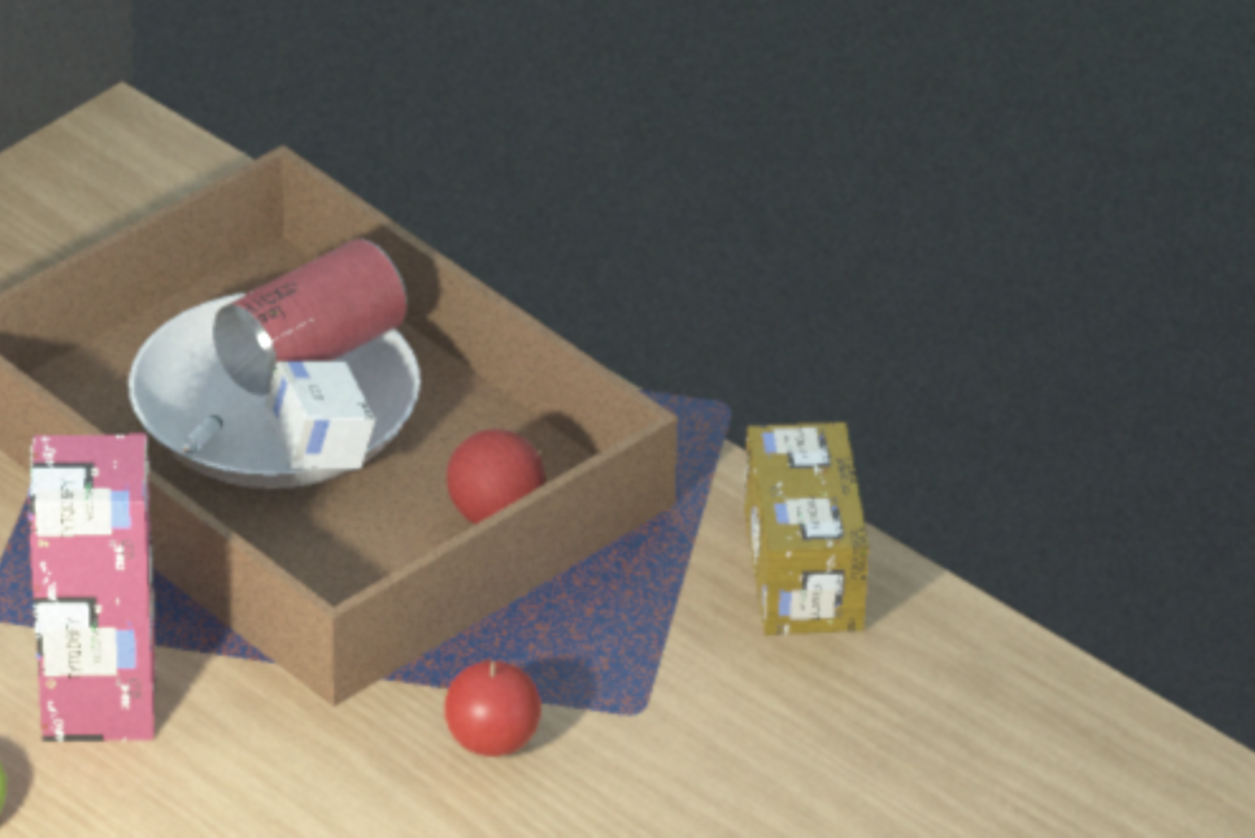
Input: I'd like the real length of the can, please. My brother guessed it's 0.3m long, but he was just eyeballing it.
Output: 0.13m
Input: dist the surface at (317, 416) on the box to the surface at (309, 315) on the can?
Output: 0.1m
